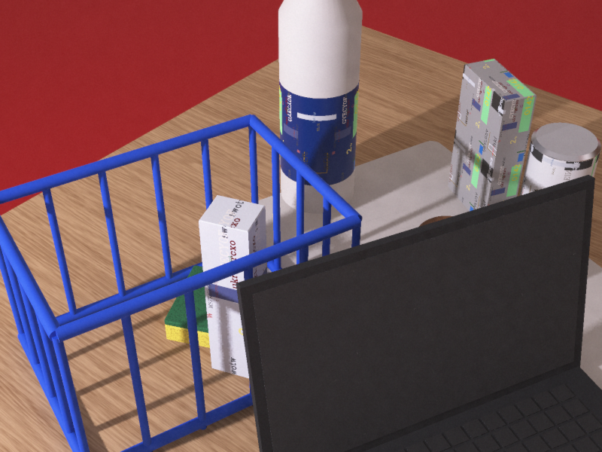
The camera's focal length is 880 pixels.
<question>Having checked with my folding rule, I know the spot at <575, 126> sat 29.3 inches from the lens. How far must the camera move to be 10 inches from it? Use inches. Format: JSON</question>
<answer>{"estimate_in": 19.3}</answer>
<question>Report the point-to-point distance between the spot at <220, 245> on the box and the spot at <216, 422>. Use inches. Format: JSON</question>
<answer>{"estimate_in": 5.1}</answer>
